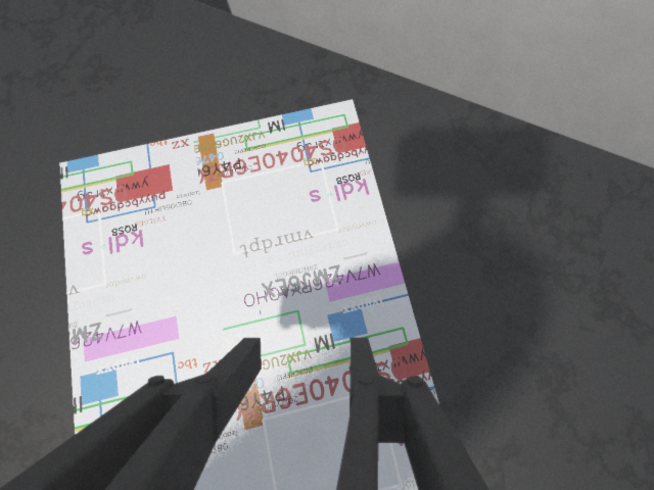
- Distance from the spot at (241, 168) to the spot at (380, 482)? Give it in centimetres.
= 21.1
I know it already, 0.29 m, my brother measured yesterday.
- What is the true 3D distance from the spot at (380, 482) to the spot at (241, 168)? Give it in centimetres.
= 29
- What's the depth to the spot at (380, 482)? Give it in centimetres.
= 25.5
